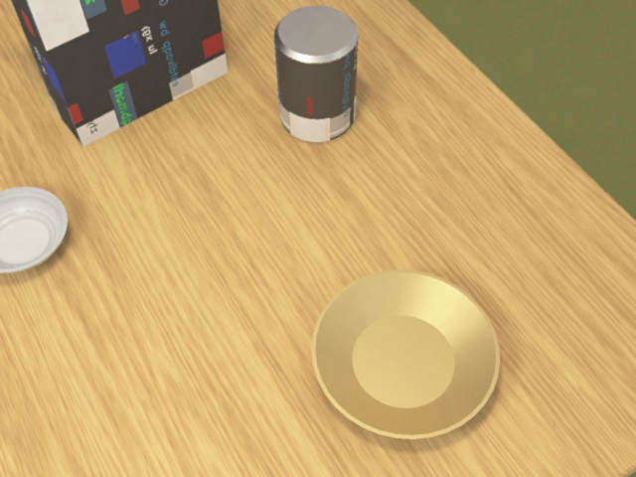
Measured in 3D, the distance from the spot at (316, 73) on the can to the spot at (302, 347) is 9.3 inches.
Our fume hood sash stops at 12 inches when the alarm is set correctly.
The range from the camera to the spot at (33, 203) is 28 inches.
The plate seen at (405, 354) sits 24.9 inches from the camera.
